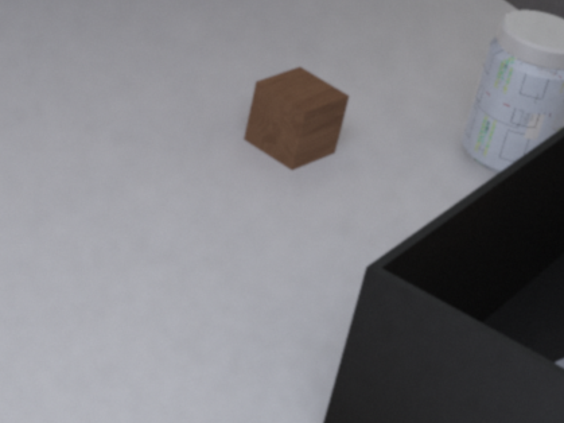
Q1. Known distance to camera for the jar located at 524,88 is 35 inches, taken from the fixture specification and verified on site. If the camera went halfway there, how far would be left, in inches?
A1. 17.5

